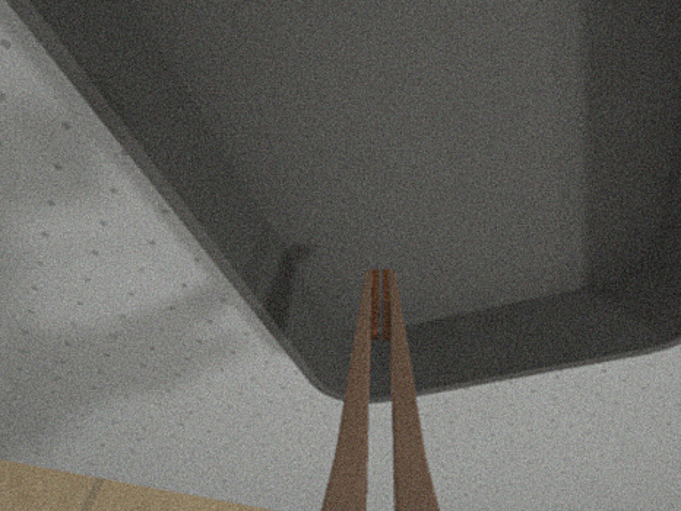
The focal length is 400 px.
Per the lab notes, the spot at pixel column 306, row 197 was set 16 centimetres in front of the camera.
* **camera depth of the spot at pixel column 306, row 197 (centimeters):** 16
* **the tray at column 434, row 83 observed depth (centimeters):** 13
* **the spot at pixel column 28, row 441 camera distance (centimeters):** 33
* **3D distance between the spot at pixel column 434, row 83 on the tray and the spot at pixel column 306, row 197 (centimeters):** 7
